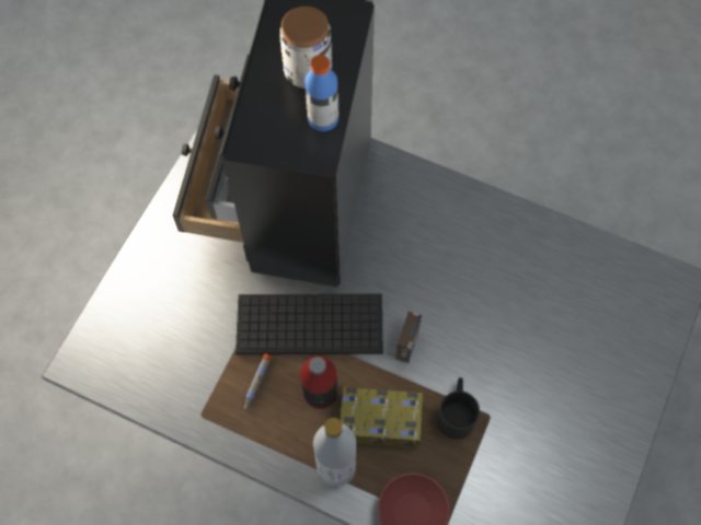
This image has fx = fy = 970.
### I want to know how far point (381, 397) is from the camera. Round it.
187 centimeters

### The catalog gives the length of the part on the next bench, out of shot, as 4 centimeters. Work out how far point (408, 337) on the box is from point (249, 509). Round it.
91 centimeters

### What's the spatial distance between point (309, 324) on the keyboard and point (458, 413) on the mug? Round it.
35 centimeters

